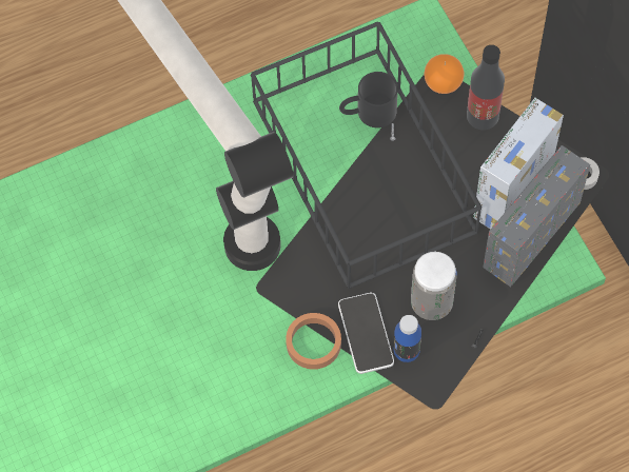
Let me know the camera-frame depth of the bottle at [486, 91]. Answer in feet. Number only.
10.6
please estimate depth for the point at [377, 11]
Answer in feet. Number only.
14.1
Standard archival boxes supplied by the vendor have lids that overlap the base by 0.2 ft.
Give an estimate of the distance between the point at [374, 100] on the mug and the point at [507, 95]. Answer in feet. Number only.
2.8
